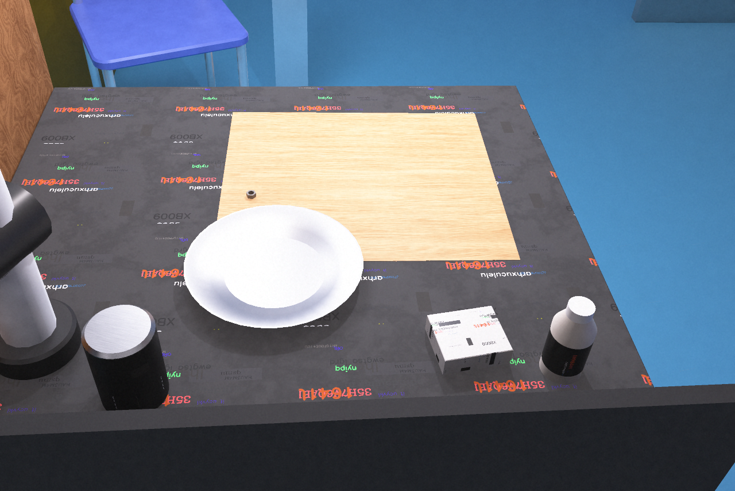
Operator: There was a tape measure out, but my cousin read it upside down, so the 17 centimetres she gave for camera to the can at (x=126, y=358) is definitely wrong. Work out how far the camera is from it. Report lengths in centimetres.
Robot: 72.7
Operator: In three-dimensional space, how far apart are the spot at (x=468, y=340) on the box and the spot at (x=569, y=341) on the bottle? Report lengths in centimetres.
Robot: 11.9
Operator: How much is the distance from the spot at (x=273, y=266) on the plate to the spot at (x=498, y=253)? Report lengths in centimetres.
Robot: 31.4
